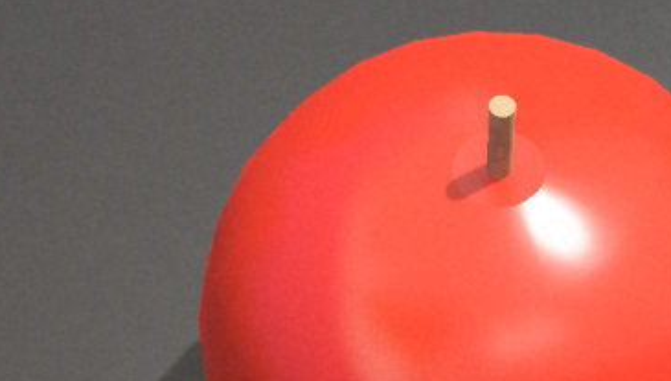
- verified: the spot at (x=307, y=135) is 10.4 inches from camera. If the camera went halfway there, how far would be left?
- 5.2 inches
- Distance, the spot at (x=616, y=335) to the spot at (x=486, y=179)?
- 1.1 inches
